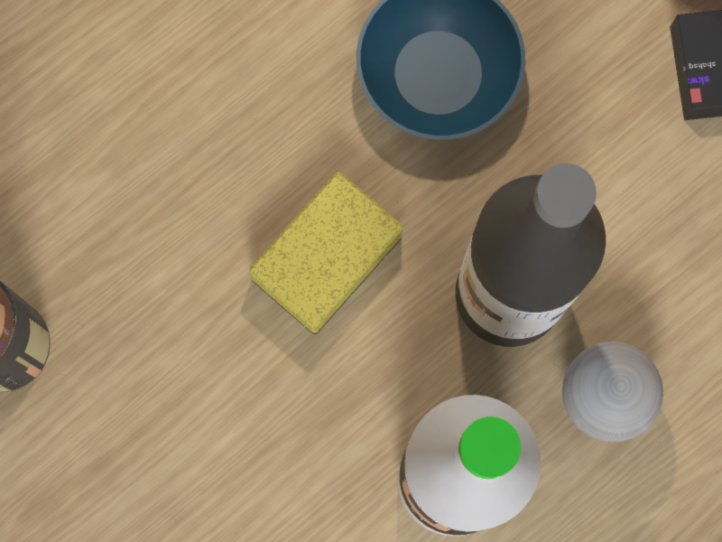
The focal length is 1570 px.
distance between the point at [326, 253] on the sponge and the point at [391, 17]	17.9 cm
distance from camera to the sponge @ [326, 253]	106.6 cm
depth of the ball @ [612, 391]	101.8 cm
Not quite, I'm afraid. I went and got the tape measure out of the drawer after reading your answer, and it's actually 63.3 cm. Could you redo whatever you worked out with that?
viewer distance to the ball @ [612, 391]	63.3 cm
